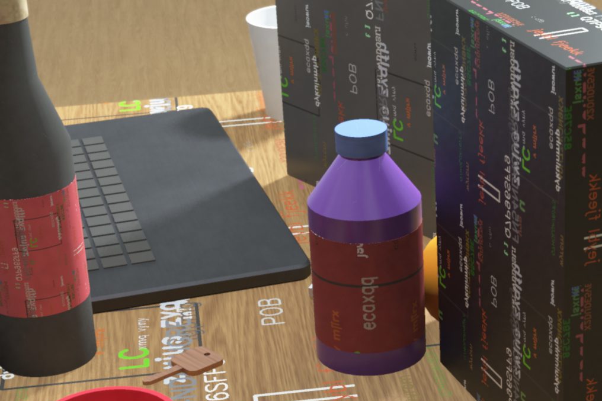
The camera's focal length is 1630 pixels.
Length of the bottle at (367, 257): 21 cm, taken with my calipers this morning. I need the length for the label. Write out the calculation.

Actual size ≈ 21.0 cm (your figure)
Answer: 21.0 cm
